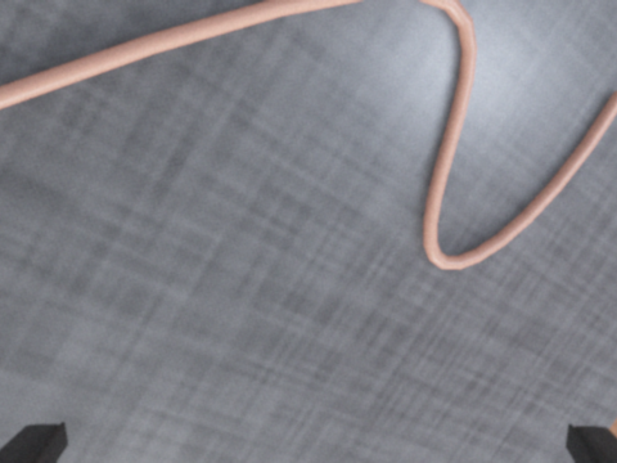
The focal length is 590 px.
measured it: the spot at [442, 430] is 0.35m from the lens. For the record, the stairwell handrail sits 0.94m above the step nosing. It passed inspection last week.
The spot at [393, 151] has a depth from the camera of 0.277m.
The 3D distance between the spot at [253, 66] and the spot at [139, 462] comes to 0.194m.
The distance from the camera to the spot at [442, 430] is 0.35m.
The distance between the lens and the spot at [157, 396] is 0.28m.
